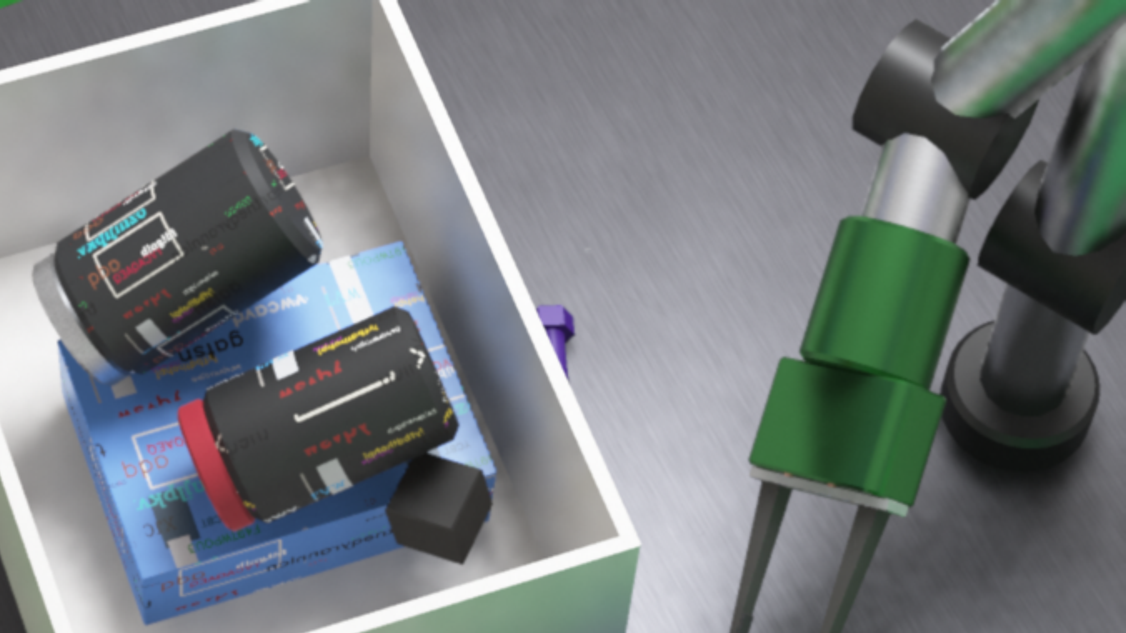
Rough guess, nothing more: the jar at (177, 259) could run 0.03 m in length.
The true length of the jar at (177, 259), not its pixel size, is 0.15 m.
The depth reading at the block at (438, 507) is 1.83 m.
